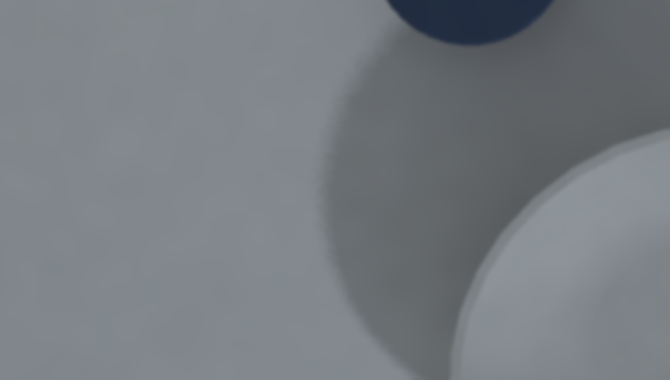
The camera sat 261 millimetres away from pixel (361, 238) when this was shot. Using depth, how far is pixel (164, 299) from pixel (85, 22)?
104 millimetres
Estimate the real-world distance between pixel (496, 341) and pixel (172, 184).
123 millimetres
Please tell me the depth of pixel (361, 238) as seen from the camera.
261 millimetres
